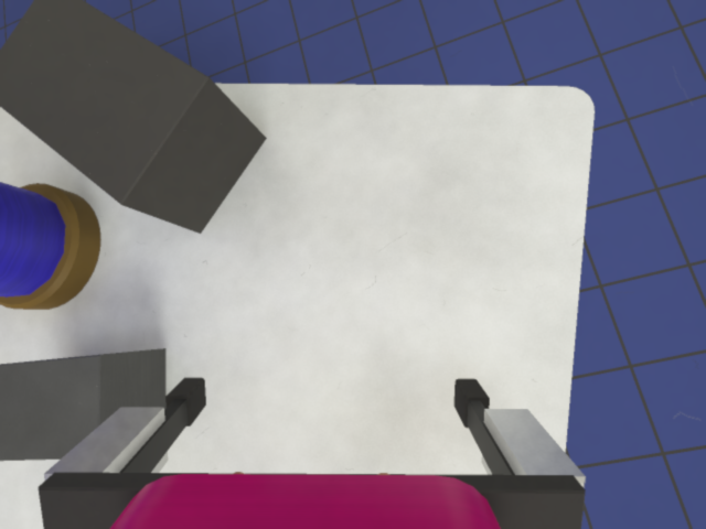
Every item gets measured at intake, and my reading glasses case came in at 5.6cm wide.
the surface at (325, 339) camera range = 22.5cm.
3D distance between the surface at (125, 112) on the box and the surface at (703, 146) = 30.2cm.
